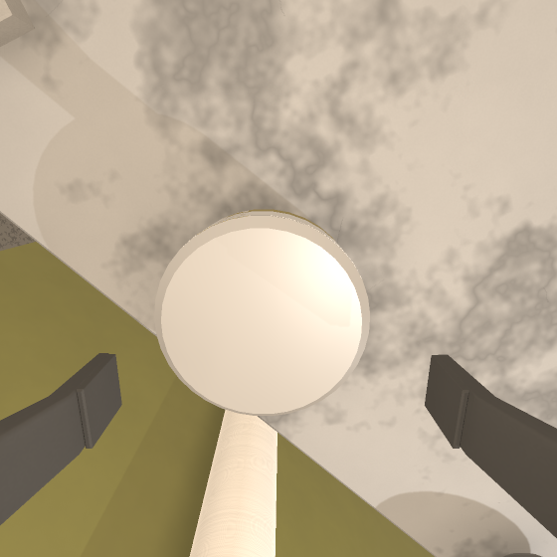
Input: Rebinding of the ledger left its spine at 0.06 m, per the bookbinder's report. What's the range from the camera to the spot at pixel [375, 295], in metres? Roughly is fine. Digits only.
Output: 0.17
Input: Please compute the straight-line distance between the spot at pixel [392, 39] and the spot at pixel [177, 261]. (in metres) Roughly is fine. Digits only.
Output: 0.12
